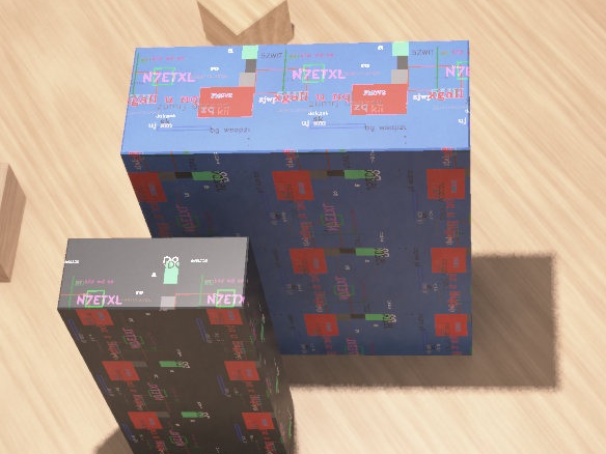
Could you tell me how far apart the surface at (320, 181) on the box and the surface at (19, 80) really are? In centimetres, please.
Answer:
34.6
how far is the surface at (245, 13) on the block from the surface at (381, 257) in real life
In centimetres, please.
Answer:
24.3
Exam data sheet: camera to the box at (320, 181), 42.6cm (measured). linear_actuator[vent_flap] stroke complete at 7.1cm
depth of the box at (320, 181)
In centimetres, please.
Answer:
42.6
